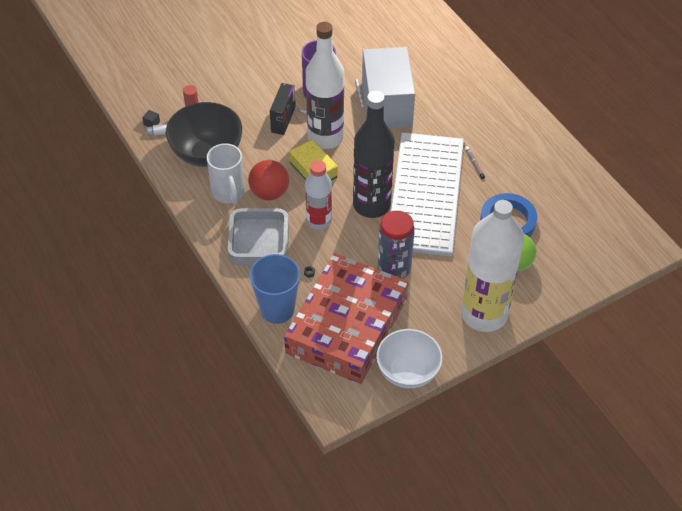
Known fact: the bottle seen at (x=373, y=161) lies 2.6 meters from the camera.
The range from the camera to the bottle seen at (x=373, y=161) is 2.6 meters.
